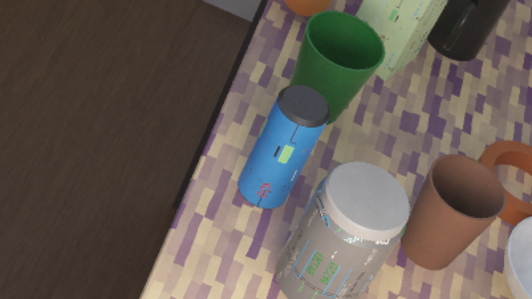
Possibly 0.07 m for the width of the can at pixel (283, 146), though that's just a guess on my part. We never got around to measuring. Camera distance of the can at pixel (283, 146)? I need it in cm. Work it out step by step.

Physical size ≈ 5.2 cm
Opposite edges: (258, 134), (307, 159)
Apparent size = √((307 − 258)² + (159 − 134)²) = 55 px
Focal length ≈ 1200 px
Depth = focal length × physical size ÷ apparent size = 1200 × 5.2 ÷ 55 = 113.5 cm
